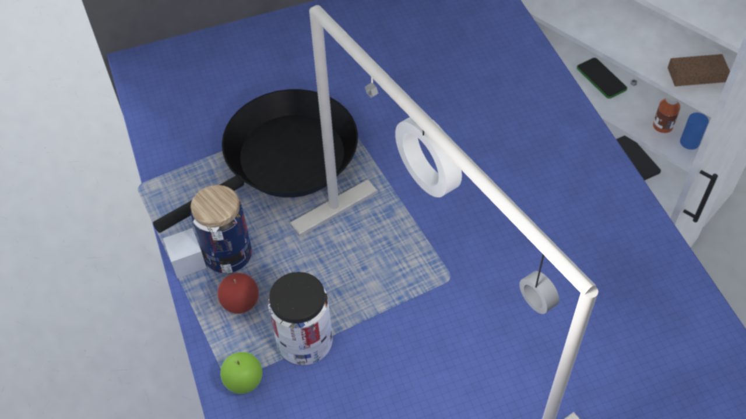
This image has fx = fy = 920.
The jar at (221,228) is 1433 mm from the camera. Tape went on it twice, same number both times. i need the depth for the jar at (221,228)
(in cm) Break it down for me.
Distance from the camera = 143.3 cm (as stated)
Answer: 143.3 cm
